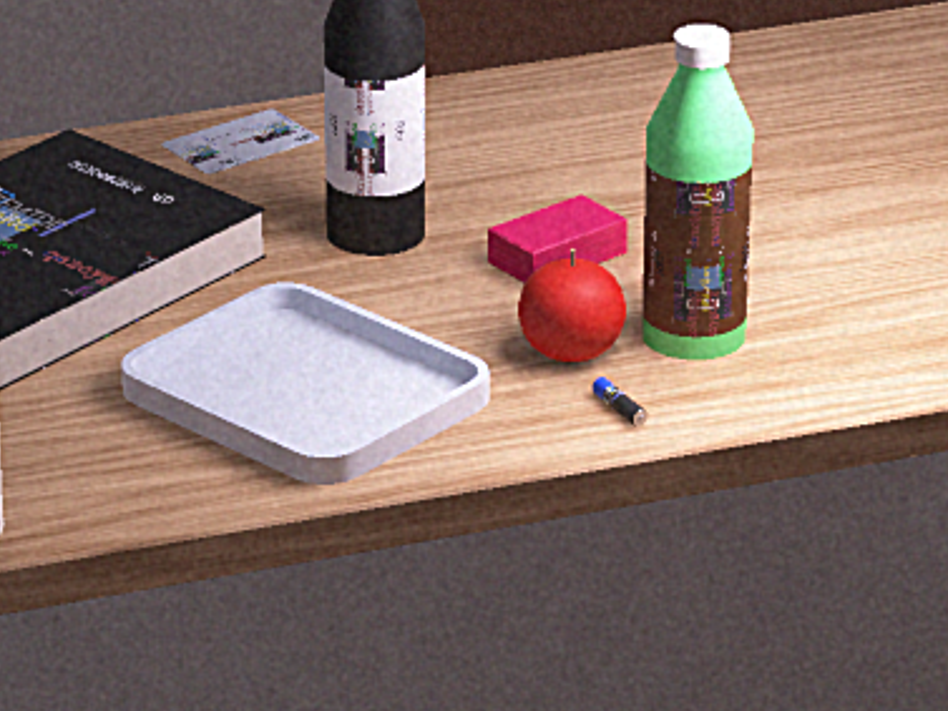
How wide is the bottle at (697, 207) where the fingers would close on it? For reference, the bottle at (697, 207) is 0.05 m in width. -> It's 0.05 m, as stated.
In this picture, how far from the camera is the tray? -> The depth is 2.22 m.
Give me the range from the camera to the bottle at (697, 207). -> That's 2.21 m.
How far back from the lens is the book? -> The camera is 2.3 m from the book.
